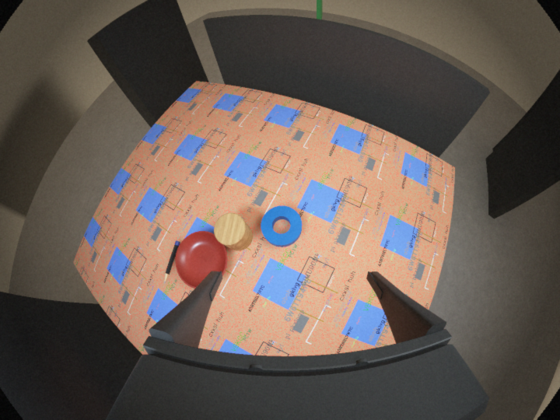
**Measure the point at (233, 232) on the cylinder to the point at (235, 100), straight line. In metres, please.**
0.395m.

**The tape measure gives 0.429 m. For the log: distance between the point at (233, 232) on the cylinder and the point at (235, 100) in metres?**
0.429m.

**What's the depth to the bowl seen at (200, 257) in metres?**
0.392m.

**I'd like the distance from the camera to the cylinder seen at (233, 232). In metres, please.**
0.344m.

